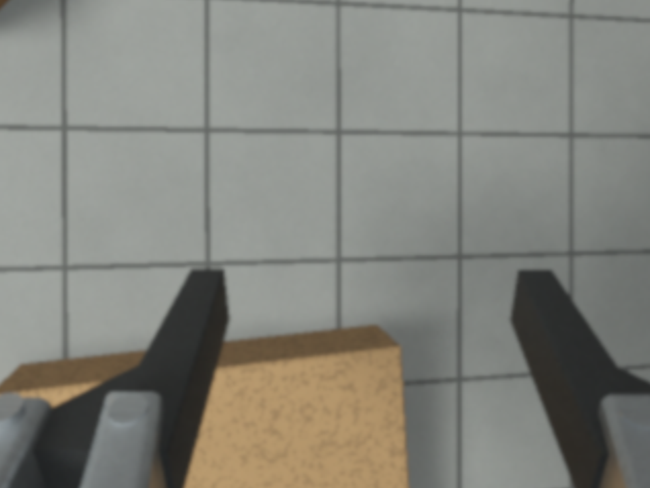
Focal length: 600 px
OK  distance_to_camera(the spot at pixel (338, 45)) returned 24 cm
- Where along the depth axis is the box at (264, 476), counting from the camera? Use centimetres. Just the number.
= 21.7
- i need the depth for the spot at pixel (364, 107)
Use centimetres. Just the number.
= 24.5
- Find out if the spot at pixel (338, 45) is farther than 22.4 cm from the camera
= yep
